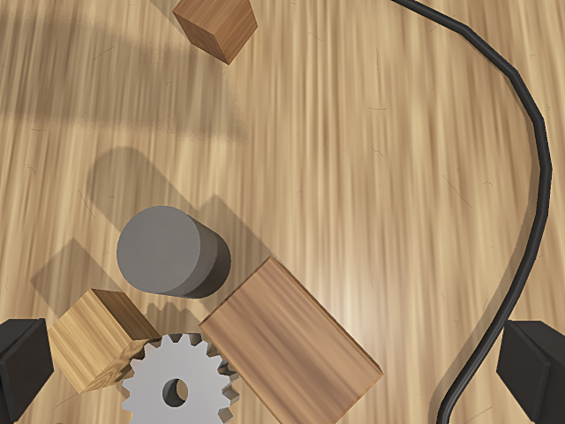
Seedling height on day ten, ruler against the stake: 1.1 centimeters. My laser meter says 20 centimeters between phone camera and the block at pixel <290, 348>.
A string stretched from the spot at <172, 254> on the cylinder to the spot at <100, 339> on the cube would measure 6 centimeters.
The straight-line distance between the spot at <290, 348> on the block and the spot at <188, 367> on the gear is 6.4 centimeters.
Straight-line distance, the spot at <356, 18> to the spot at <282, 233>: 14.4 centimeters.
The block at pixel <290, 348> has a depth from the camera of 20 centimeters.
